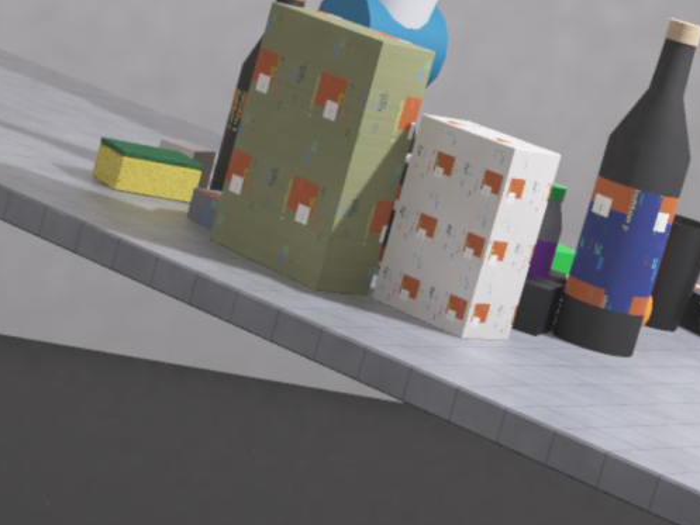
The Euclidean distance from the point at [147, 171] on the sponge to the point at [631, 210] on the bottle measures 0.48 meters.
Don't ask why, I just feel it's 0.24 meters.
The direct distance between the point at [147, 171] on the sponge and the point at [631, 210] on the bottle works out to 0.48 meters.
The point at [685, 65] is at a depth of 2.12 meters.
